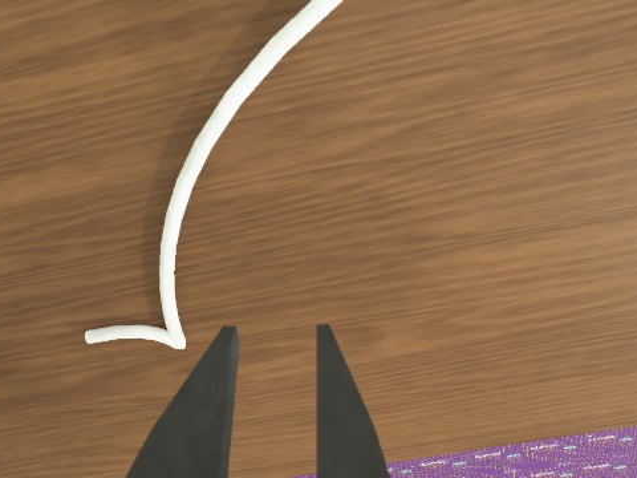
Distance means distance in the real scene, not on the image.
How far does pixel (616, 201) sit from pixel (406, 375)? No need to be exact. Around 14 cm
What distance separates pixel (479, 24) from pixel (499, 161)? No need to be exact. Around 6 cm
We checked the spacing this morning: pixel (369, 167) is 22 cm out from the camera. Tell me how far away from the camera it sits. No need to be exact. 22 cm
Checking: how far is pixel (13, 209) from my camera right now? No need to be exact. Around 23 cm
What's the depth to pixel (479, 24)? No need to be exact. Around 19 cm
